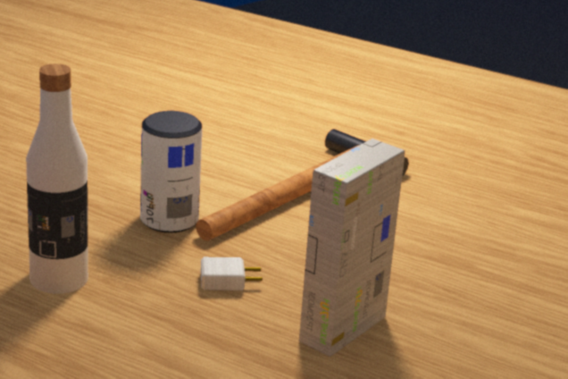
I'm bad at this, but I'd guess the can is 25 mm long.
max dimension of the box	197 mm
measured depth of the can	1341 mm
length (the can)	133 mm
